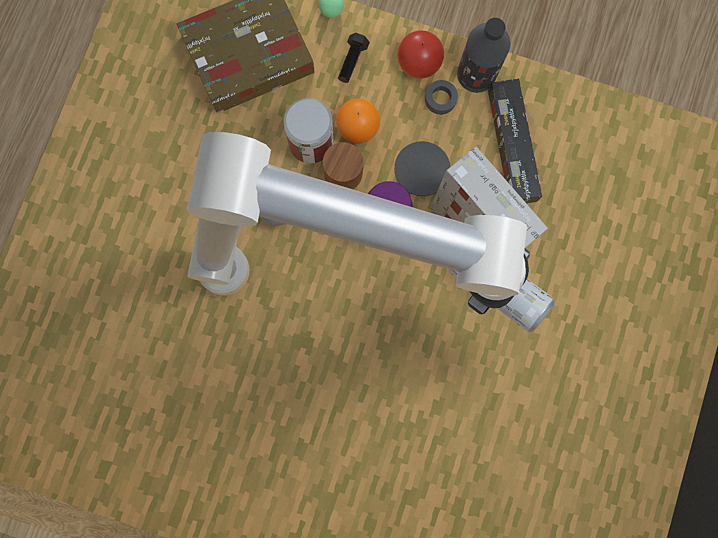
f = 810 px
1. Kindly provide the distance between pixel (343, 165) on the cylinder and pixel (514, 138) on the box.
0.28 meters.
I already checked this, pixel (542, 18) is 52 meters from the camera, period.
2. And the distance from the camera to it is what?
Roughly 2.11 meters. The 52 meters figure must have the wrong number or unit.
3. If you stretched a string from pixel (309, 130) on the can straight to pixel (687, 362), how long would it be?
0.71 meters.
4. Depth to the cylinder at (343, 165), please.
1.27 meters.
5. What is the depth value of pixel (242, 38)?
1.32 meters.
